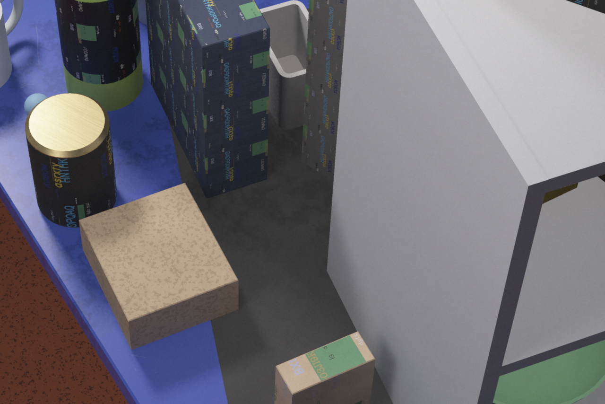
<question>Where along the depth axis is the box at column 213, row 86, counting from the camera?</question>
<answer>135.4 cm.</answer>
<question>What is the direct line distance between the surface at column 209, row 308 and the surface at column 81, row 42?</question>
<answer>28.3 cm.</answer>
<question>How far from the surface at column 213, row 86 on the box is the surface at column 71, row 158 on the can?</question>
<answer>13.9 cm.</answer>
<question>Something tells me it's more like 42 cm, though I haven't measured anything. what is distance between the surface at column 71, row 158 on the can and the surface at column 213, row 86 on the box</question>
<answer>13.9 cm.</answer>
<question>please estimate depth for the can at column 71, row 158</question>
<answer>136.6 cm.</answer>
